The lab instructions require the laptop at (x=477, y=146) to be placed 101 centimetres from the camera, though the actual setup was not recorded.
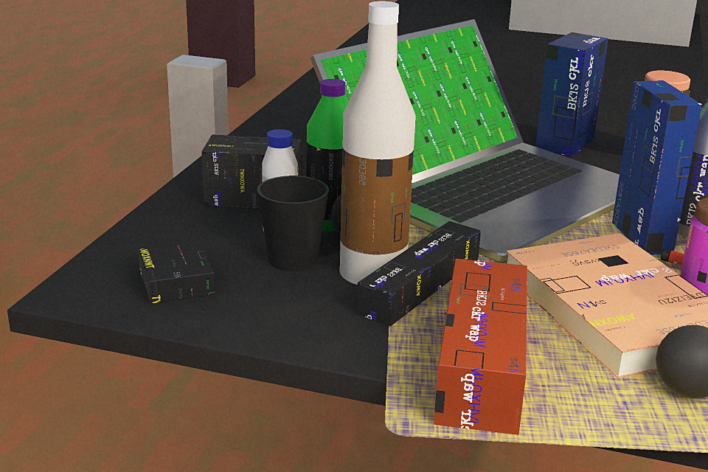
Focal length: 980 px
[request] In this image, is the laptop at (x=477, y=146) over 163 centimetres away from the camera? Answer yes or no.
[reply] no
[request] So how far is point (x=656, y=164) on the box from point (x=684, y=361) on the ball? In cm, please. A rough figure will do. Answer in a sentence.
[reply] My estimate is 32 centimetres.
